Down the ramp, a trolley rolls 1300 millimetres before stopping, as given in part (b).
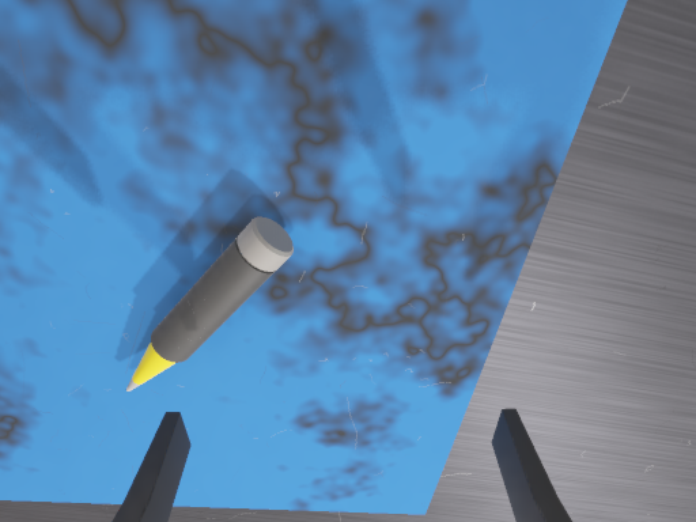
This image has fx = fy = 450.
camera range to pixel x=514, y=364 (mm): 190
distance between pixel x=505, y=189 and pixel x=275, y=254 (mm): 76
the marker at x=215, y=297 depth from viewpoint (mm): 145
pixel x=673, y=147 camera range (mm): 138
